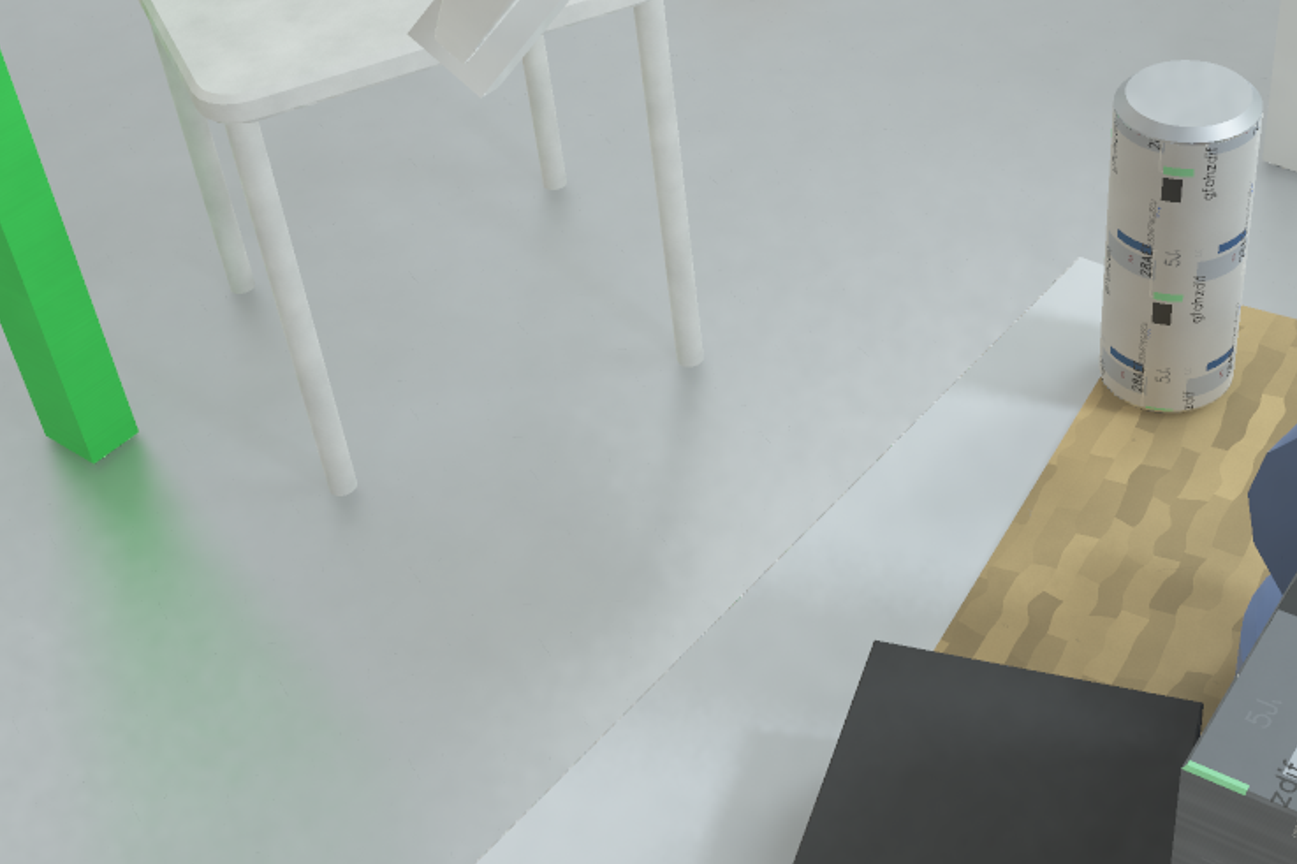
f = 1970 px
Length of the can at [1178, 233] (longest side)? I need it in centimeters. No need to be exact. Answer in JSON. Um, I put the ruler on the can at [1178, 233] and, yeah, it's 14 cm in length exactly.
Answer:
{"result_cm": 14}
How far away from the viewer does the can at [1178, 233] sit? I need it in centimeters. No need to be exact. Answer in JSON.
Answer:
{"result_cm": 72}
